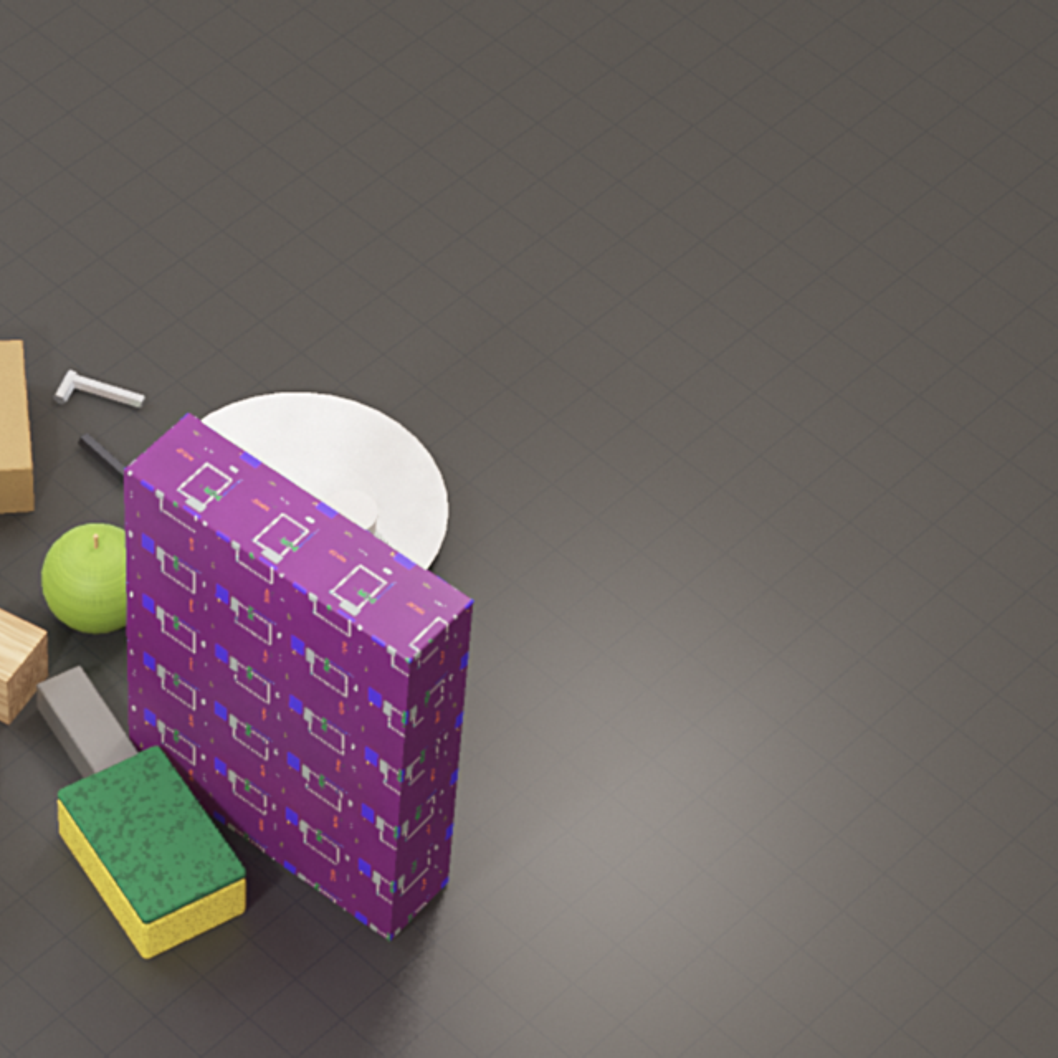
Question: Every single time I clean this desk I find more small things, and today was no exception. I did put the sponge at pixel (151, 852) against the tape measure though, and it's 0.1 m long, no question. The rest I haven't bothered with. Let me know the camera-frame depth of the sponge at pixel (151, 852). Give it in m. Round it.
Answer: It's 2.1 m away.

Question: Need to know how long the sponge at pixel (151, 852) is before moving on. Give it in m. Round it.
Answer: According to the information above, 0.1 m.

